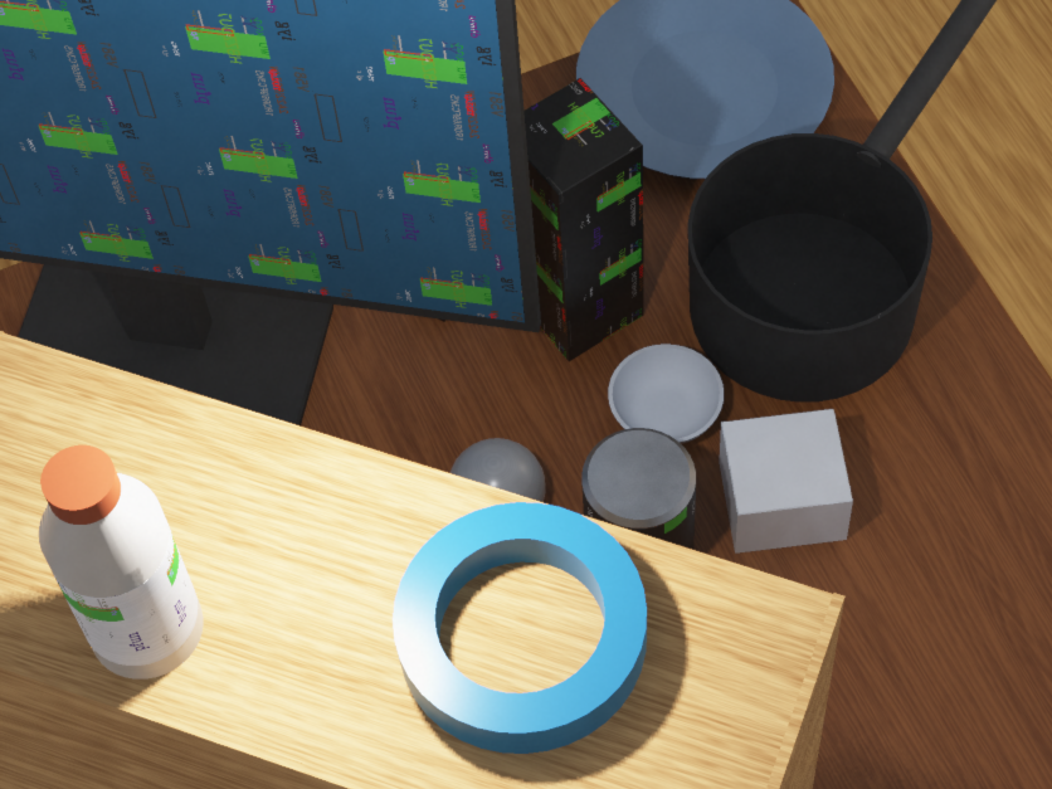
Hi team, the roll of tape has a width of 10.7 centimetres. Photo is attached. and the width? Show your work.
Actual span ≈ 10.7 cm (your figure)
Answer: 10.7 cm
